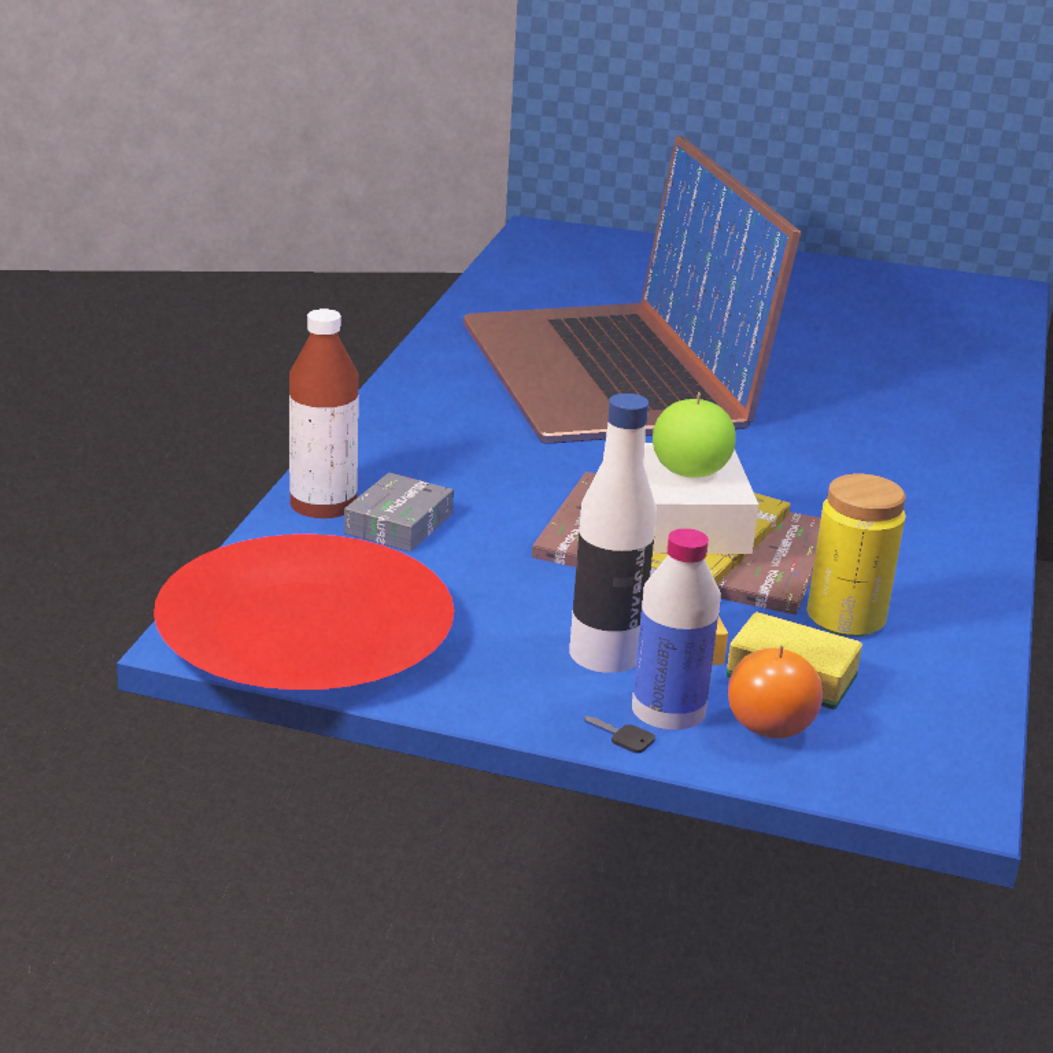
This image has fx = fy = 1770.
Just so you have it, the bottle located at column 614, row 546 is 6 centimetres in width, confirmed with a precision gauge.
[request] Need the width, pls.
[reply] 6 centimetres
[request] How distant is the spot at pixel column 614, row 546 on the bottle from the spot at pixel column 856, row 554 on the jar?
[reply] 23 centimetres
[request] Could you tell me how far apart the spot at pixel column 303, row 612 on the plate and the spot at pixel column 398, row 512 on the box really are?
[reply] 17 centimetres
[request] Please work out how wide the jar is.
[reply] 7 centimetres
